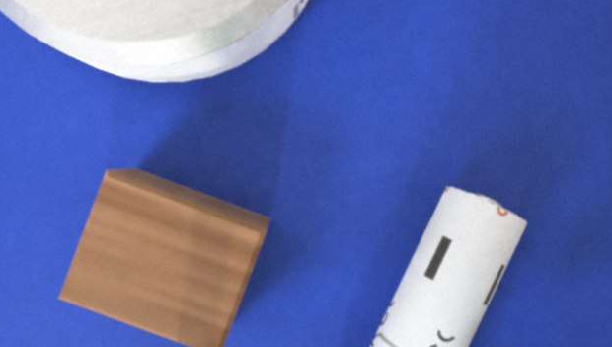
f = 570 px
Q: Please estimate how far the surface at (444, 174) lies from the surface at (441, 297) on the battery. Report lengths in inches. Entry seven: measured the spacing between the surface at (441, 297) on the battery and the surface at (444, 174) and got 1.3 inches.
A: 1.3 inches
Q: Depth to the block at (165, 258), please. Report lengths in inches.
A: 4.7 inches
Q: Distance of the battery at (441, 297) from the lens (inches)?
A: 5 inches
